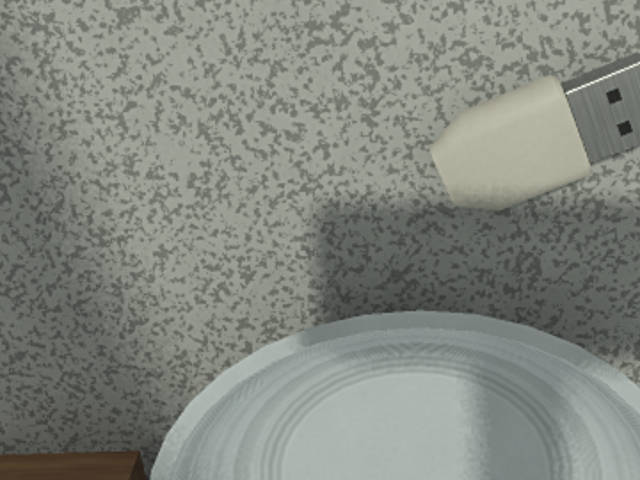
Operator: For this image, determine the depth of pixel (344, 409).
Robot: around 149mm
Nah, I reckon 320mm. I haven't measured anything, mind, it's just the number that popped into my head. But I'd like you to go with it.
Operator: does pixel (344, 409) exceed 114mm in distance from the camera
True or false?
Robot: true
